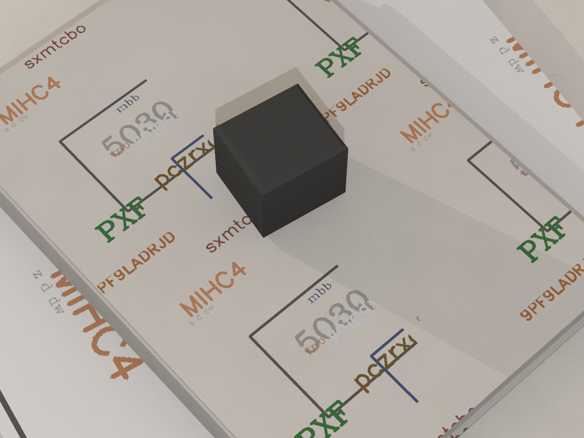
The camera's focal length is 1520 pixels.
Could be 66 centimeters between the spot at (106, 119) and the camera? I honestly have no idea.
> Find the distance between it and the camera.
Around 49.2 centimeters
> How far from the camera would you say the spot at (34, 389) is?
Around 46.3 centimeters
